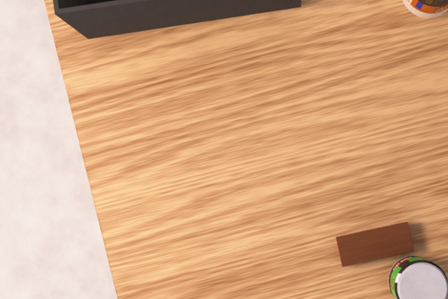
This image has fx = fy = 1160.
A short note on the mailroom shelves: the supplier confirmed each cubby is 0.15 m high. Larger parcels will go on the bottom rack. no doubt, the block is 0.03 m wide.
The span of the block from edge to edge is 0.03 m.
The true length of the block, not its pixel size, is 0.07 m.
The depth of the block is 1.17 m.
